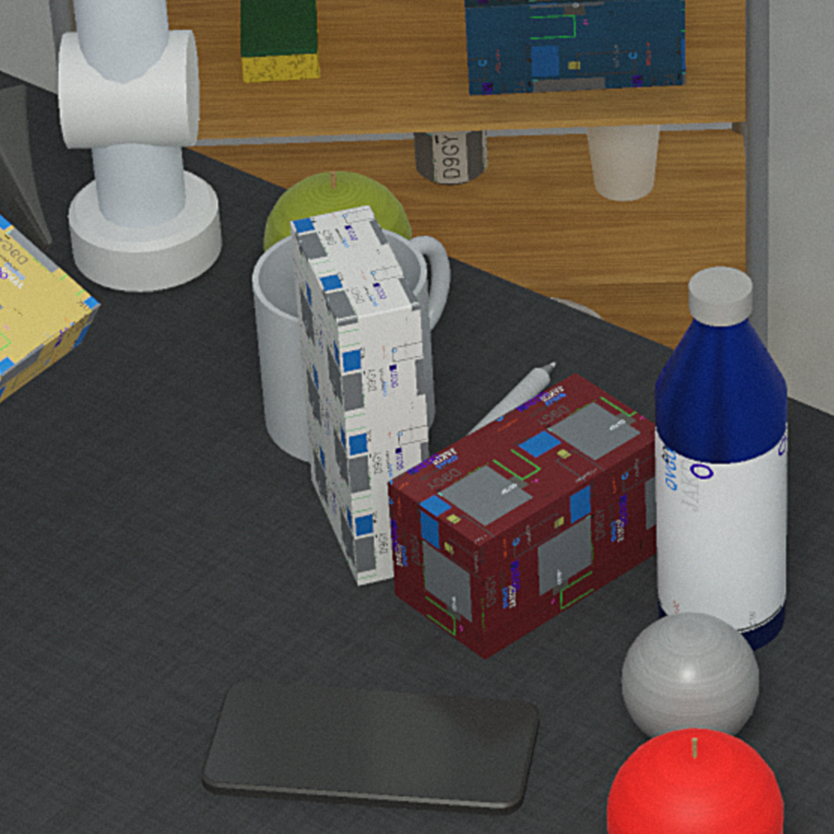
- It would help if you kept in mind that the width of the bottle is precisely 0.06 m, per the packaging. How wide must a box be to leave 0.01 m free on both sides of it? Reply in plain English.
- That comes to 0.08 m.
